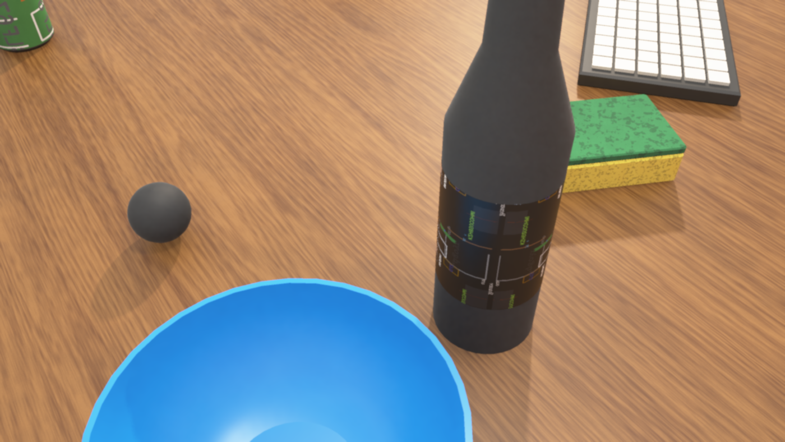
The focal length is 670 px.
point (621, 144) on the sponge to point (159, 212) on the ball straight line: 31 cm
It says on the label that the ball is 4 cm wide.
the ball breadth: 4 cm
